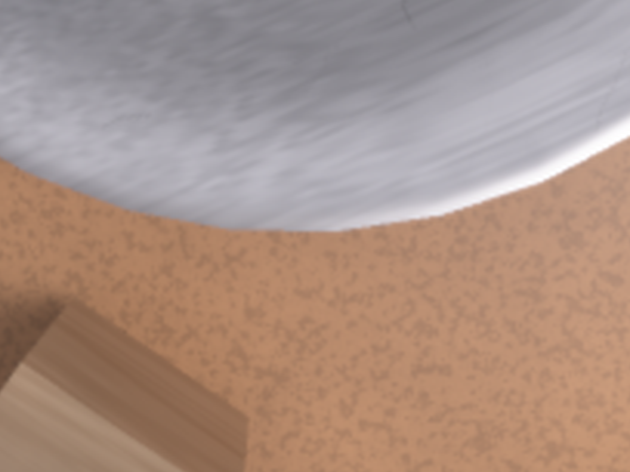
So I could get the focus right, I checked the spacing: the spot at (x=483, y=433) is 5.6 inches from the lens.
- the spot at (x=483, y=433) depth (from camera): 5.6 inches
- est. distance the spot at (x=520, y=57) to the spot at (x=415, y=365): 1.7 inches
